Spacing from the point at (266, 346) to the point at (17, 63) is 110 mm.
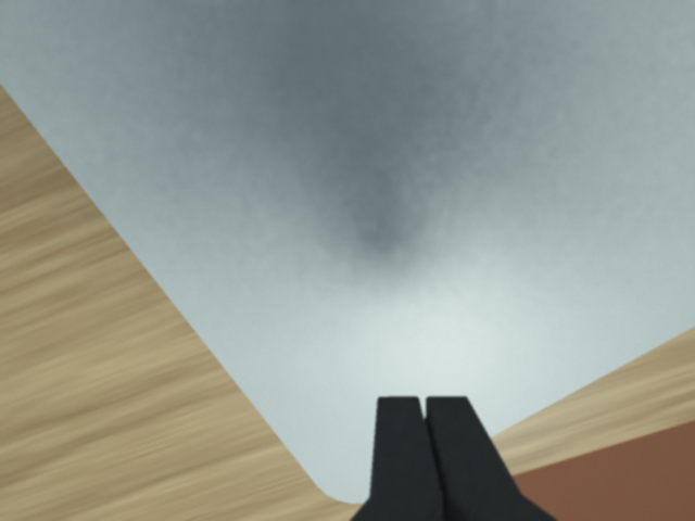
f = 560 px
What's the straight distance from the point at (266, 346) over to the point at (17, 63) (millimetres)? 110
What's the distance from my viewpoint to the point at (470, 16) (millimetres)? 151
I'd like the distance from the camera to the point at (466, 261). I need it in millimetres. 169
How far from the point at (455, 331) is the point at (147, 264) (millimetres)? 98
